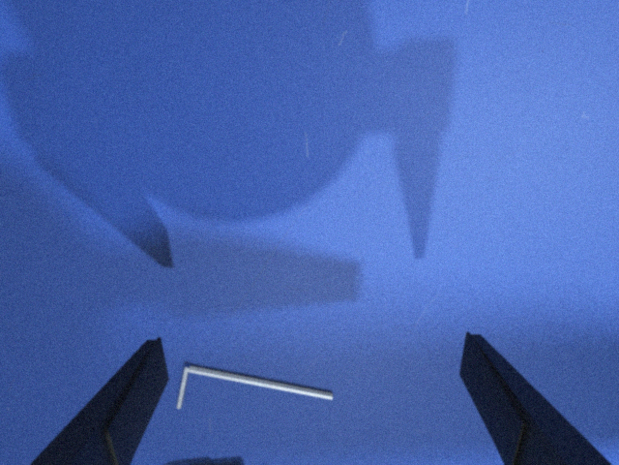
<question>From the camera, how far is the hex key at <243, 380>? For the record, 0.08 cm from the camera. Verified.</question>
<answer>I think there's been a mix-up: it looks like 16.8 cm, not 0.08 cm.</answer>
